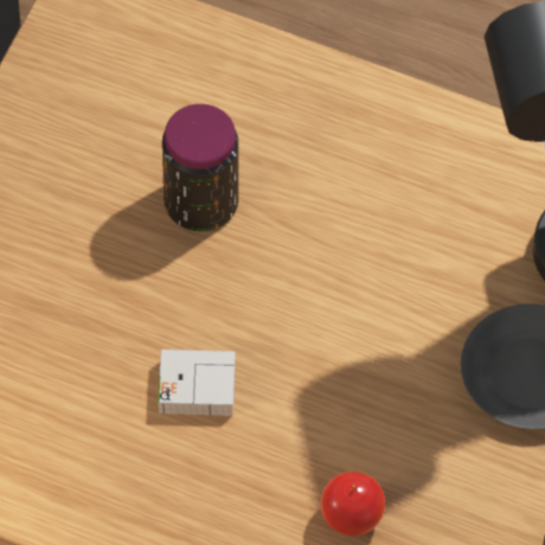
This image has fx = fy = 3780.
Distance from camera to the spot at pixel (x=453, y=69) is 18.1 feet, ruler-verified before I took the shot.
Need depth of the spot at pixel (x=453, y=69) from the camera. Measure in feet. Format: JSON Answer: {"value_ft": 18.1}
